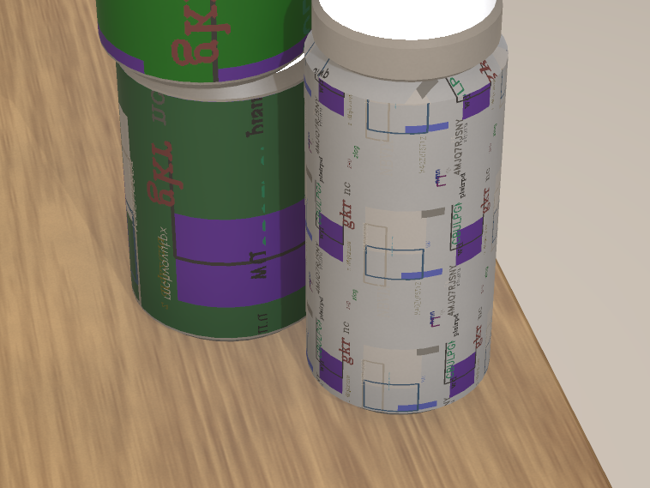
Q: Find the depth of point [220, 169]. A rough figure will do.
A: It's roughly 69 cm from the lens.
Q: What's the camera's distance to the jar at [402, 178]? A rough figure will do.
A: It's 64 cm away.
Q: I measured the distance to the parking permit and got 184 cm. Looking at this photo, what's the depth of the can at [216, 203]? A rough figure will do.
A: 70 cm or so.
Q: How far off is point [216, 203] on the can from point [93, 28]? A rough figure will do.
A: ~24 cm
